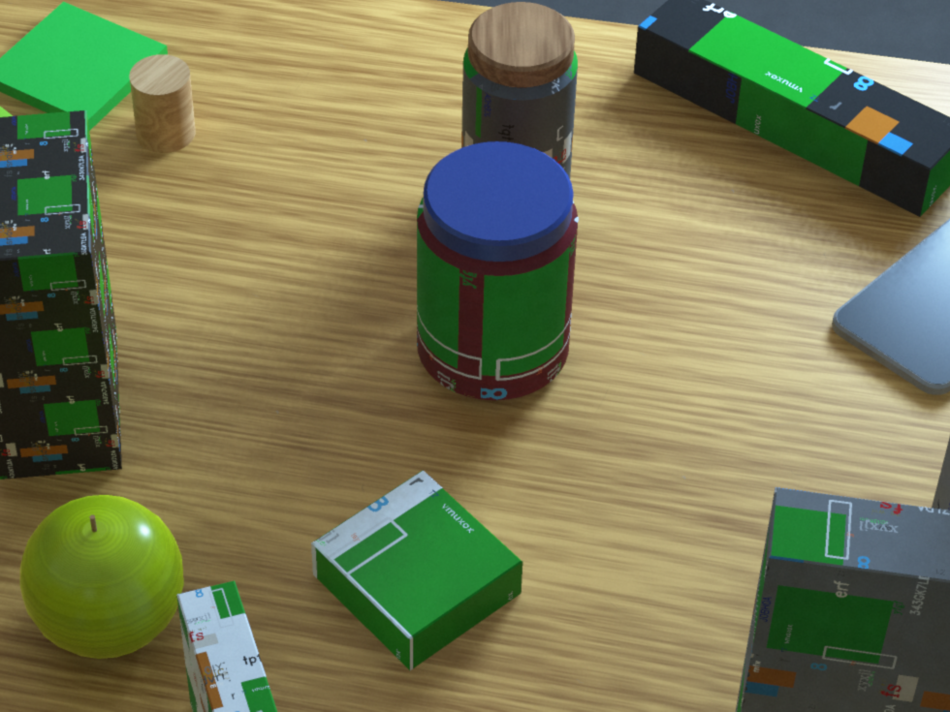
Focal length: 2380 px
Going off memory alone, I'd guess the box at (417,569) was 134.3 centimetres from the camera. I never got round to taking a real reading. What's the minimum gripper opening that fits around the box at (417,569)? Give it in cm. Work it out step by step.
Distance from the camera ≈ 117.0 cm
Edge pixels: (352, 613), (480, 523)
Span in the image = √((480 − 352)² + (613 − 523)²) = 156 px
Actual span = distance from the camera × span in the image / focal length = 117.0 × 156 / 2380 = 7.7 cm
